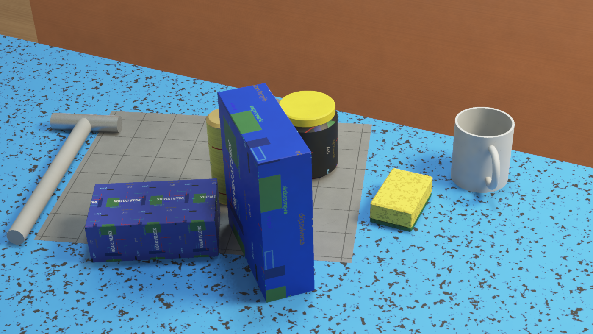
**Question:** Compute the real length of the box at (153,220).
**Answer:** 17.1 centimeters

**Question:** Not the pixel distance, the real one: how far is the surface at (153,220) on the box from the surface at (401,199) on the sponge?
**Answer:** 33 centimeters

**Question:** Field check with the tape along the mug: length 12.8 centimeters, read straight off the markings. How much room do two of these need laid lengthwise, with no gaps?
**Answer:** 25.6 centimeters

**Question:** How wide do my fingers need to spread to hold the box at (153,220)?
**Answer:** 11.3 centimeters

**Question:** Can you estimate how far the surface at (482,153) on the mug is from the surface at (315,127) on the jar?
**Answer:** 24.2 centimeters

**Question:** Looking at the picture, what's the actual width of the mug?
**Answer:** 8.3 centimeters

